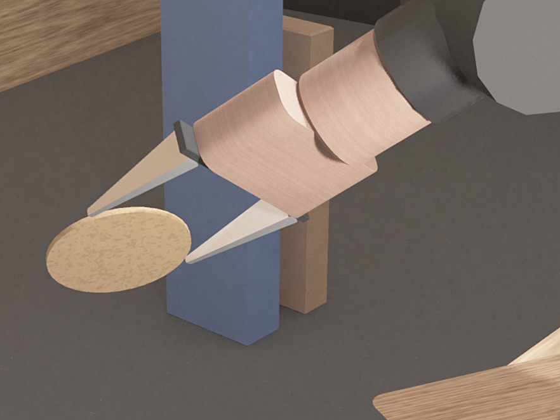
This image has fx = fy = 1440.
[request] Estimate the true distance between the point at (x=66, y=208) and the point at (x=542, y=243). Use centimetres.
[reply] Around 113.4 cm.
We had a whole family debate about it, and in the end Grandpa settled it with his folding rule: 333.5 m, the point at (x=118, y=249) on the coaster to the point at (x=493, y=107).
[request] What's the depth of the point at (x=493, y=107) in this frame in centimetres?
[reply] It's roughly 418.7 cm from the lens.
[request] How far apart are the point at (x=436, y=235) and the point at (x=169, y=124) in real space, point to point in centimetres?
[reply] They're about 83.4 cm apart.
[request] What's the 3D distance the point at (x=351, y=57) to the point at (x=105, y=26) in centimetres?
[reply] Just about 384.6 cm.
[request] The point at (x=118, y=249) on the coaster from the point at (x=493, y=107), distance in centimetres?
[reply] About 333.5 cm, going by the photo. Is 333.5 m a typo?
